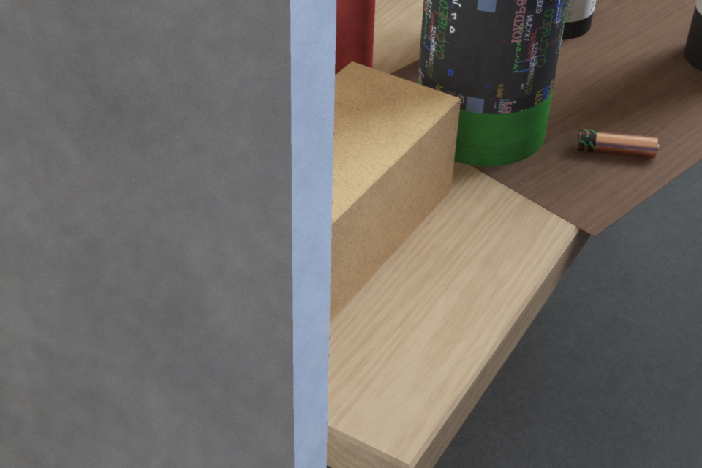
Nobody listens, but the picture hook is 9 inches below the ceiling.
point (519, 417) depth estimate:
59.5 inches.
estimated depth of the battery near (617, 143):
27.6 inches.
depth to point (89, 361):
14.8 inches.
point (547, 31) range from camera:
25.4 inches.
